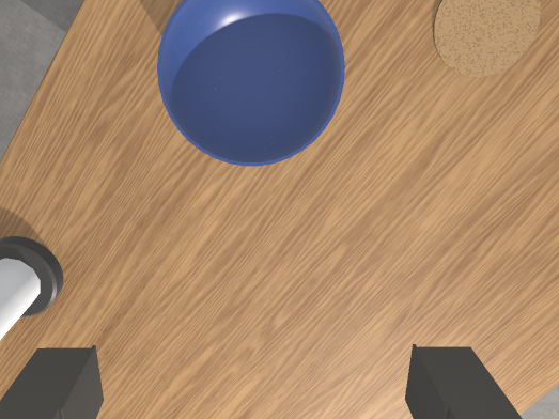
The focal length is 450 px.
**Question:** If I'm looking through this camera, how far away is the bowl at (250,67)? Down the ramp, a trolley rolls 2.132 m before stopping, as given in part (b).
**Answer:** It's roughly 0.408 m from the lens.

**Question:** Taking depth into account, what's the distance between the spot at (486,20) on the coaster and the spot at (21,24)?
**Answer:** Approximately 1.172 m.

